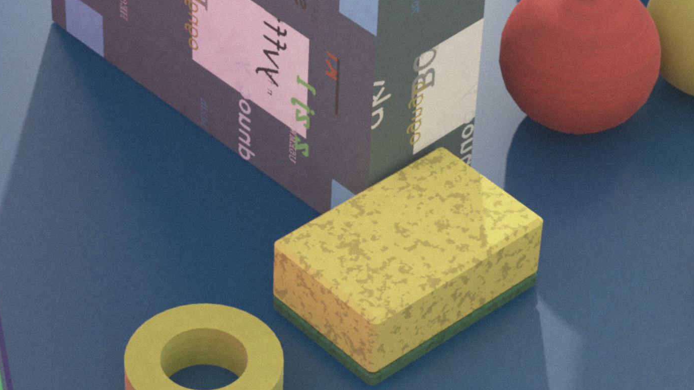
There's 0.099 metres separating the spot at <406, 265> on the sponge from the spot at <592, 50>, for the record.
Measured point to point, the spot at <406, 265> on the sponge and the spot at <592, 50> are 0.099 metres apart.
